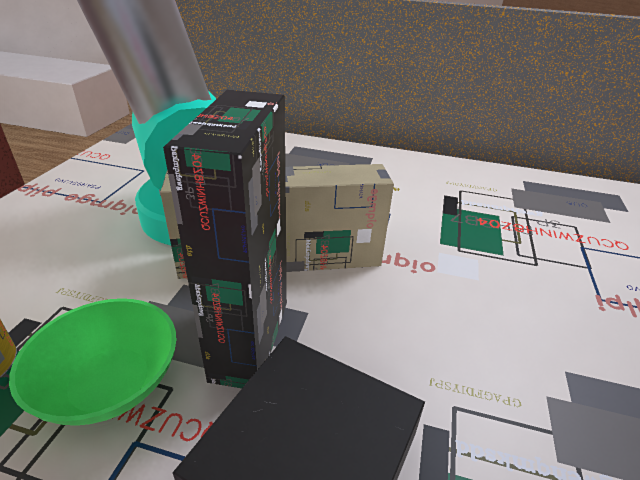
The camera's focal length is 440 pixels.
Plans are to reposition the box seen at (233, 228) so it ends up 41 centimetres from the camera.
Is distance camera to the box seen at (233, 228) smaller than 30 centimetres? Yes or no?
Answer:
Yes
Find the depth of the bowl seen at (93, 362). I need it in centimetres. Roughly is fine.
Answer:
31
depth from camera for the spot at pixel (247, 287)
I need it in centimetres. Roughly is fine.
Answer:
24
